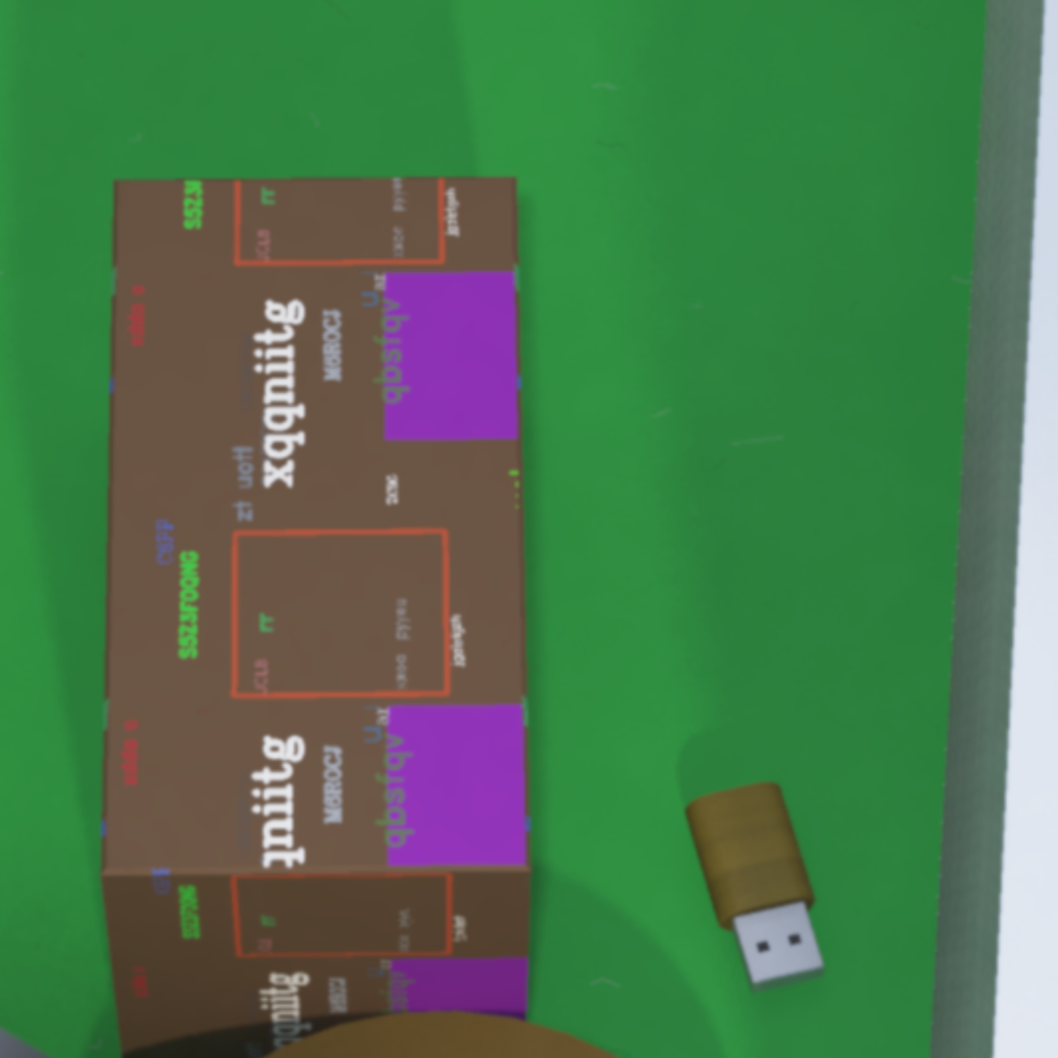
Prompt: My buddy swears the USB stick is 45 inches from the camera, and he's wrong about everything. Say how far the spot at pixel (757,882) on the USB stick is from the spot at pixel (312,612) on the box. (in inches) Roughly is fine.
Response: 4 inches

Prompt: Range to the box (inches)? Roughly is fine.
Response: 36 inches

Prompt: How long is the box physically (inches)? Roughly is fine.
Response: 5 inches

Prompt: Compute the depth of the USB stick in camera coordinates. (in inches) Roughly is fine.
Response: 38 inches

